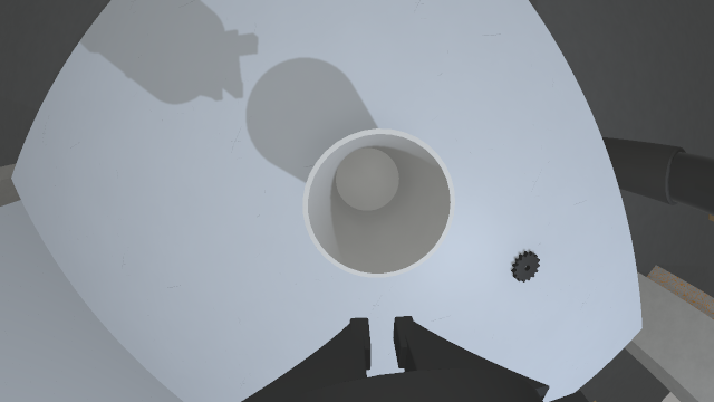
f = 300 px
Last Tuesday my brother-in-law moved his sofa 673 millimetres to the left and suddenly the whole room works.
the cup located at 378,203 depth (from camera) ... 274 millimetres
